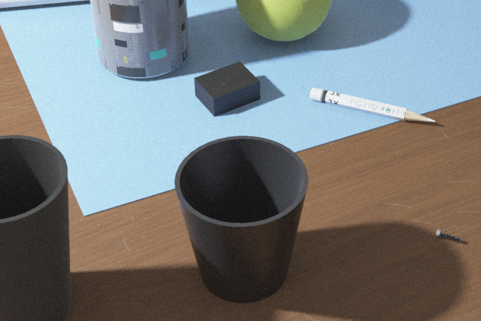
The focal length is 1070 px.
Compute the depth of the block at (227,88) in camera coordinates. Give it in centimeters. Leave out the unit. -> 80.2
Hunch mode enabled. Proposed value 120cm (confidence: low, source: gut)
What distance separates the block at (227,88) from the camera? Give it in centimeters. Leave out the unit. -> 80.2
